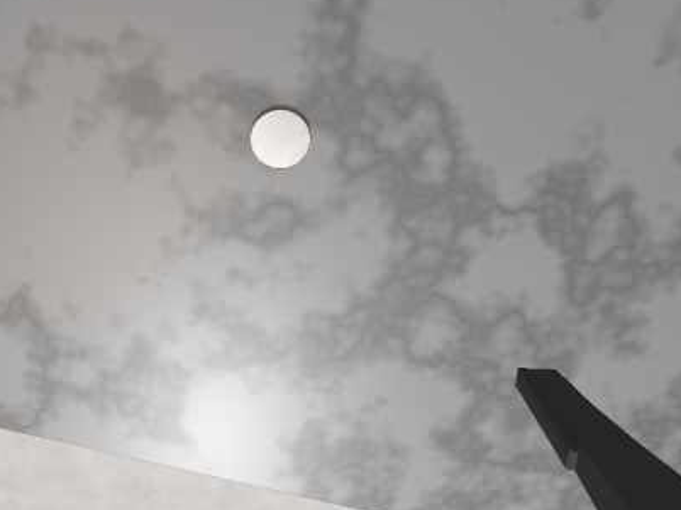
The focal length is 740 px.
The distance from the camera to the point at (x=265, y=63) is 0.299 m.
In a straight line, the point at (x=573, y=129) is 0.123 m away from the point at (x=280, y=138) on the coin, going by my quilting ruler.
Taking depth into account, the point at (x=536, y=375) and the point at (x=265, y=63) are 0.195 m apart.
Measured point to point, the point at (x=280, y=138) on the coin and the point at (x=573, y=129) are 0.123 m apart.
